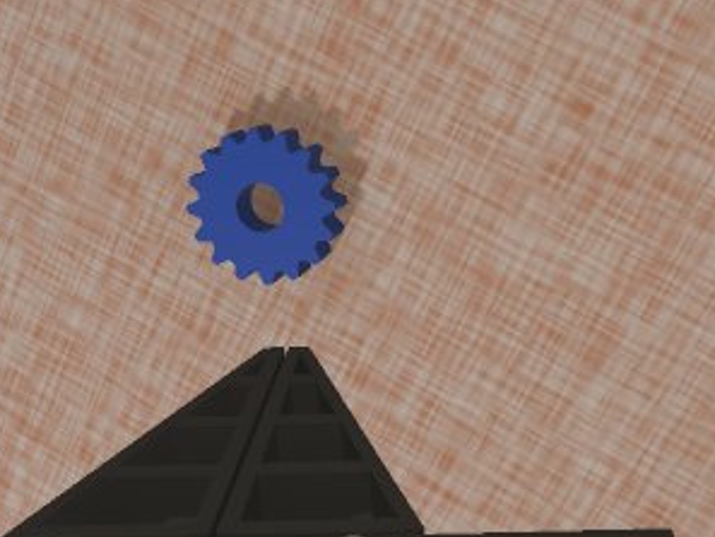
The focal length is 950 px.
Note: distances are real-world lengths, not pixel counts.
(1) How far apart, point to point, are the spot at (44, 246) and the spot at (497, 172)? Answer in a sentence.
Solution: It's about 5.8 inches.
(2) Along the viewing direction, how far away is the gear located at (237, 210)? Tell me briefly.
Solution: Roughly 11 inches from the viewpoint.
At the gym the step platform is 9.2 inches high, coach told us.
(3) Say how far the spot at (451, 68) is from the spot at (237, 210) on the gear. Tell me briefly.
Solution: Somewhere around 2.9 inches.
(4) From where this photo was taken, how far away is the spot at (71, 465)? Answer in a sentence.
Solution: Its depth is about 13.2 inches.
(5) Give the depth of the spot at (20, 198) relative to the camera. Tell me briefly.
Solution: 12.3 inches.
